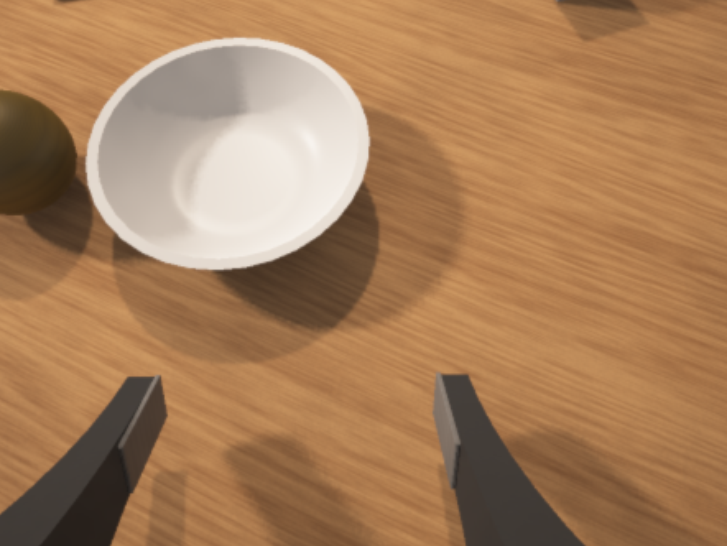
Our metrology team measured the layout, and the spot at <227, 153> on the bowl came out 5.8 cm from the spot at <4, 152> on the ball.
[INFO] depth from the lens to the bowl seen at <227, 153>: 16.4 cm
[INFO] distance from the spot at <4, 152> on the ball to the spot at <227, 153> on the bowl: 5.8 cm
